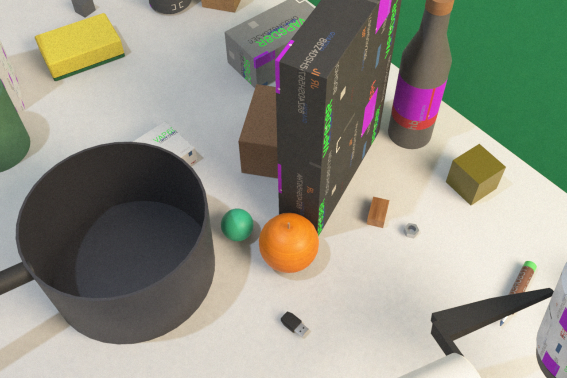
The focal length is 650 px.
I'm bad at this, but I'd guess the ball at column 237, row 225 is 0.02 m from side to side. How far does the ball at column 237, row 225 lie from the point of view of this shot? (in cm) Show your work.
True span ~ 3.8 cm
Edge pixels: (220, 224), (253, 224)
Apparent span = 253 - 220 = 33 px
Depth = focal length * true span / apparent span = 650 * 3.8 / 33 = 74.8 cm
